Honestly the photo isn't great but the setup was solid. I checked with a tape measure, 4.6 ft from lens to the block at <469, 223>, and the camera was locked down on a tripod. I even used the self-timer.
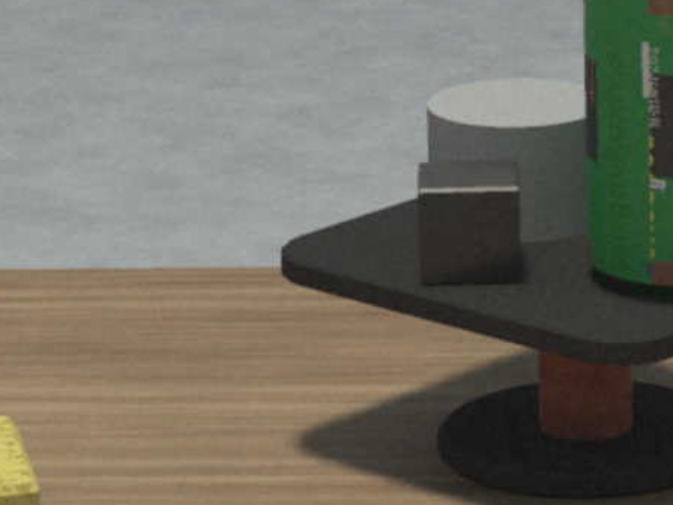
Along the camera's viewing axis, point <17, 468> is 4.5 ft out.
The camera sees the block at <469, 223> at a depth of 4.6 ft.
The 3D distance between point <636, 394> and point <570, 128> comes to 0.3 ft.
